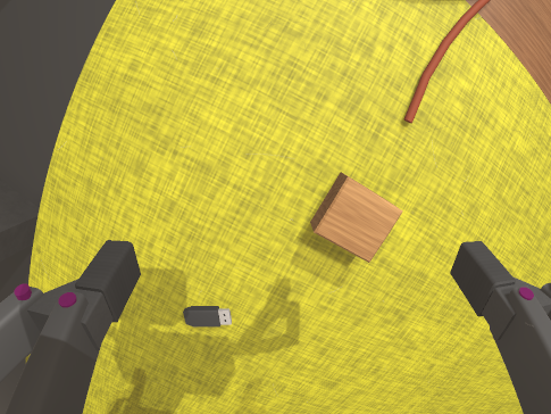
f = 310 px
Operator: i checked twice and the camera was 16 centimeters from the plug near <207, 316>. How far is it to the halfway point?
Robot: 8 centimeters
